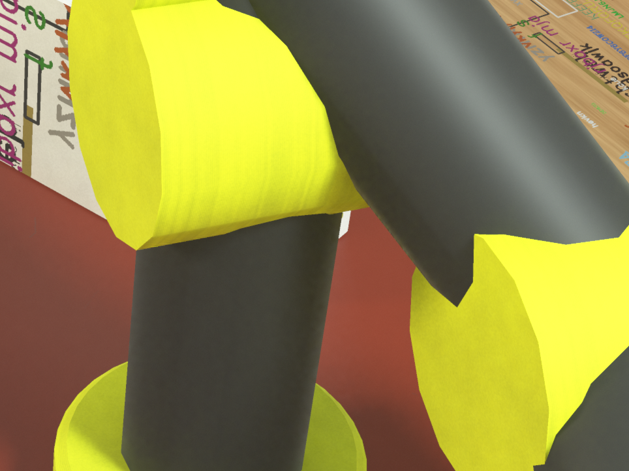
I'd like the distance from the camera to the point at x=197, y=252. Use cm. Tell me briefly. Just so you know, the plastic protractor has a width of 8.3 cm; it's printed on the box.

Close to 58.8 cm.

